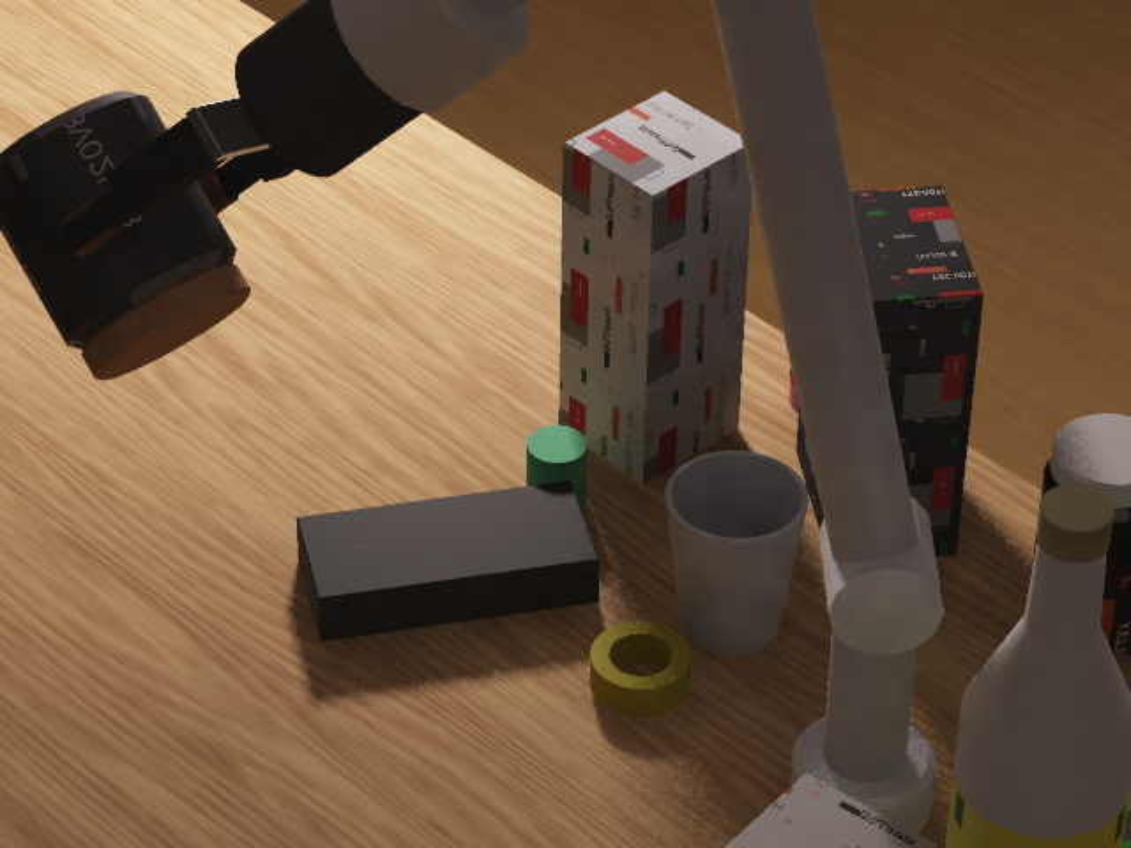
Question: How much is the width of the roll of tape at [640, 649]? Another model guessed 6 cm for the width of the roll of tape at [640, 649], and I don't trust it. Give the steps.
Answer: Distance ≈ 182.2 cm
Opposite edges: (591, 669), (690, 669)
Apparent size = 690 − 591 = 99 px
Focal length ≈ 3640 px
Physical size = distance × apparent size ÷ focal length = 182.2 × 99 ÷ 3640 = 5.0 cm
